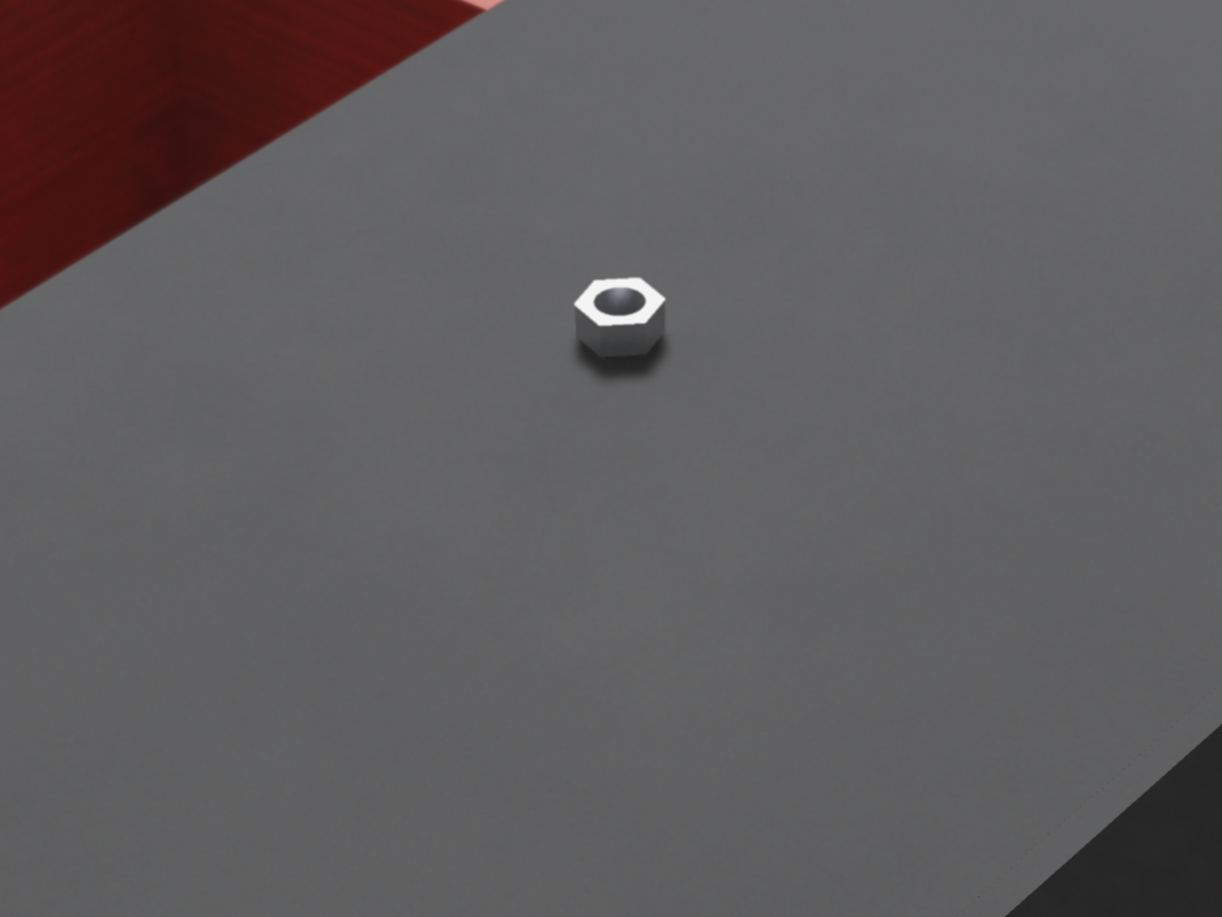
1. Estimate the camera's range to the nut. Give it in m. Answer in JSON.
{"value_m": 0.569}
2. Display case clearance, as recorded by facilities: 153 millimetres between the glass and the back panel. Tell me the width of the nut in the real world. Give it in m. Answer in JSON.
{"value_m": 0.011}
